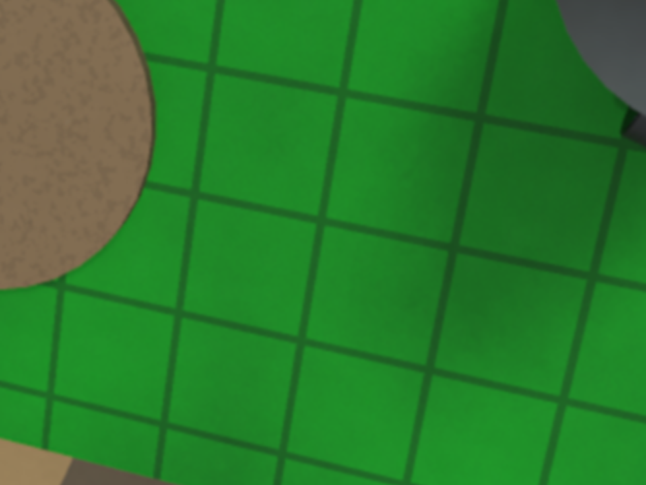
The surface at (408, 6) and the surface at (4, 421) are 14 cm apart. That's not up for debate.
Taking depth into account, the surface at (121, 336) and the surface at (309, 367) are 4.4 cm apart.
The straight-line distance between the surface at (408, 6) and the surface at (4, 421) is 14 cm.
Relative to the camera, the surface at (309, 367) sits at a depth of 29.1 cm.
